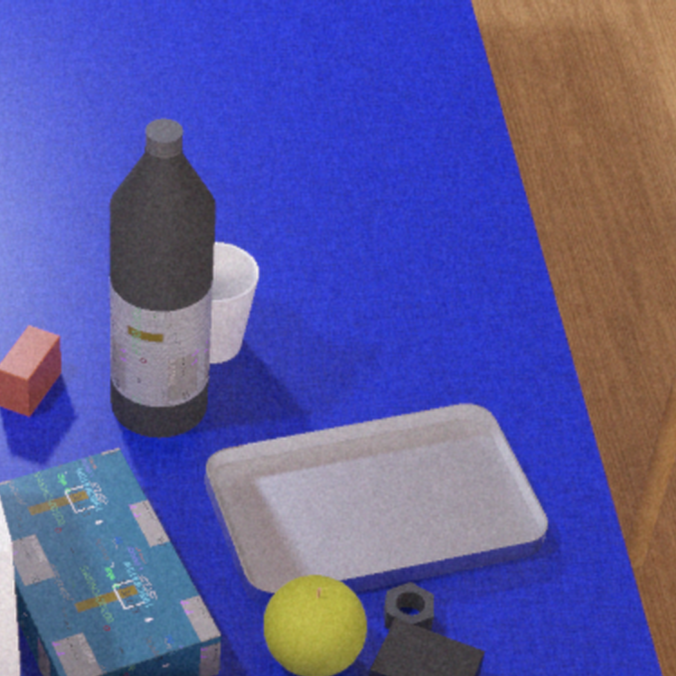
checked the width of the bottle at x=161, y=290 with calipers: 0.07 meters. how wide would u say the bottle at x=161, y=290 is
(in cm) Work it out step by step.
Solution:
Actual size = 7.0 cm (given)
So the width is 7.0 cm.
